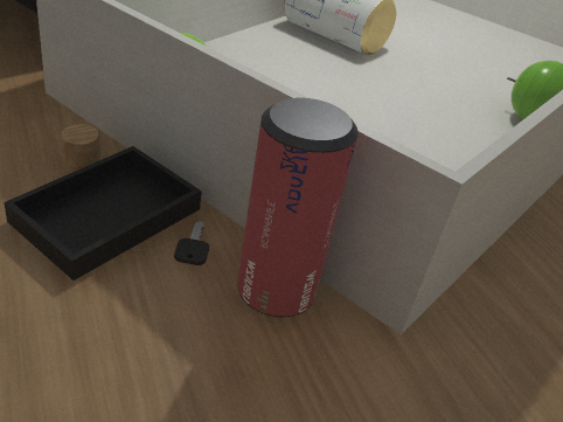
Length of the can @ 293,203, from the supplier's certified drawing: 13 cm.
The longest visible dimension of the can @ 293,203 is 13 cm.
